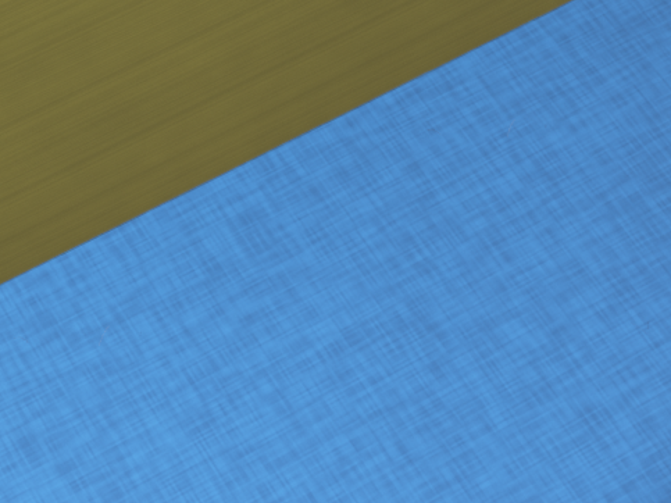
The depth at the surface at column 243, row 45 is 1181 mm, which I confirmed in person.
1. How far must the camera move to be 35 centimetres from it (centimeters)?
It works out to 83.1 centimetres.
